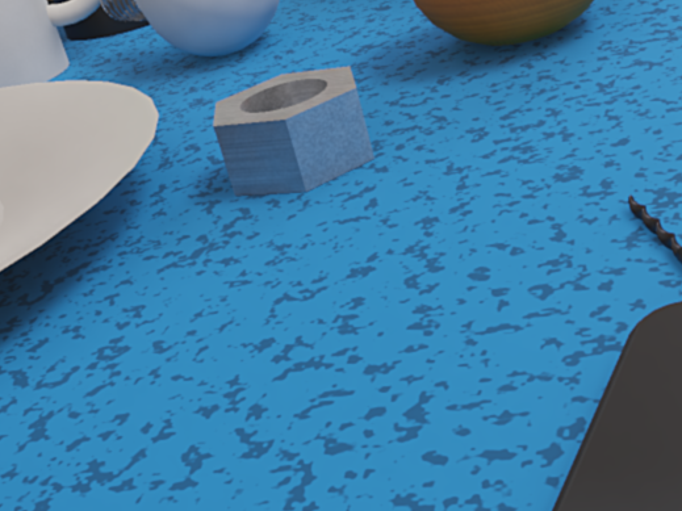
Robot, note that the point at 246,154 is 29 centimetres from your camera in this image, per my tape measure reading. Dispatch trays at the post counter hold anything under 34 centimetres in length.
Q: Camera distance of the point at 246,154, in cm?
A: 29 centimetres
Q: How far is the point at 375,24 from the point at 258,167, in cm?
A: 16.3 centimetres
